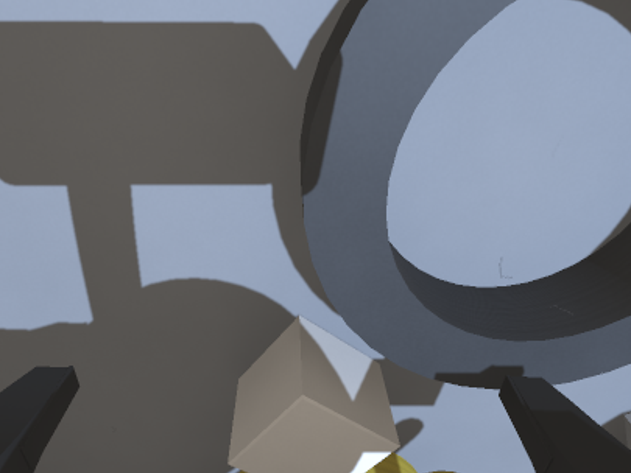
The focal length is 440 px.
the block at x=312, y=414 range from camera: 10.3 cm
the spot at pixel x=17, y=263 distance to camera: 11.6 cm
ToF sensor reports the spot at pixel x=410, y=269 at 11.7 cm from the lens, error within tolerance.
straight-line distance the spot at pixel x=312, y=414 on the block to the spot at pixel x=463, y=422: 7.8 cm
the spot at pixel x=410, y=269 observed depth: 11.7 cm
